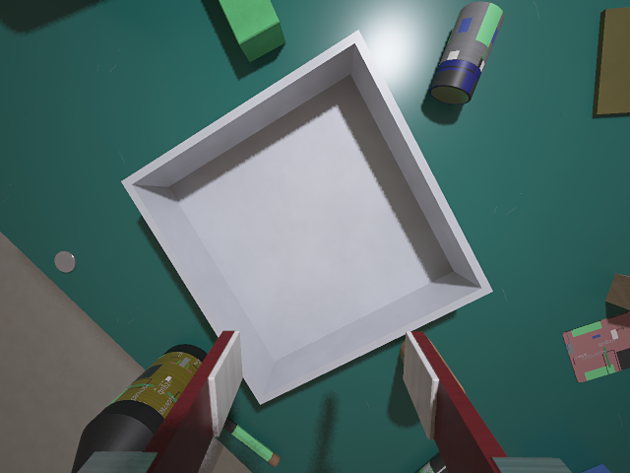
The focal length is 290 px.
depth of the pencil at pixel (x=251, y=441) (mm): 296
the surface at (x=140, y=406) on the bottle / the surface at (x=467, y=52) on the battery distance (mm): 354
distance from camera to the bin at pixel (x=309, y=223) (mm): 267
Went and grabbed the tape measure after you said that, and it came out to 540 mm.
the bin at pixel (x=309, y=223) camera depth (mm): 540
